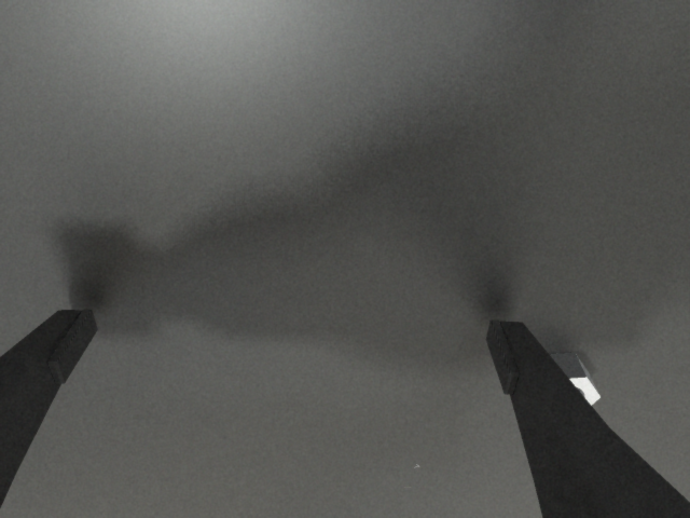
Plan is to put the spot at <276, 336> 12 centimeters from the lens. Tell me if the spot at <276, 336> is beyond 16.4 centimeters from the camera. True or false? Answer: False
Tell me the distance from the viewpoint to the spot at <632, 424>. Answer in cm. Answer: Measured from the camera, the spot at <632, 424> is 15.1 centimeters away.
